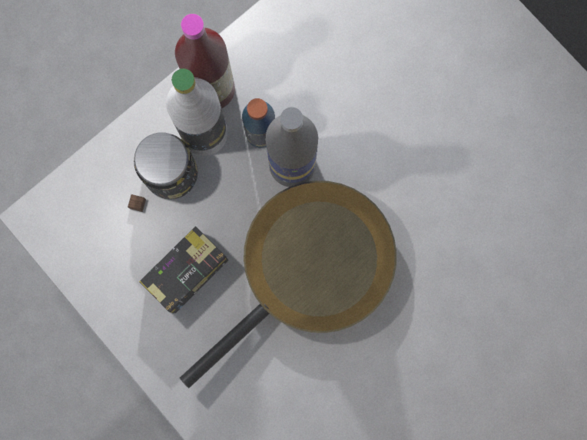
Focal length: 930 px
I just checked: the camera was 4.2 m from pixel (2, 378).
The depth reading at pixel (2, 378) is 4.2 m.
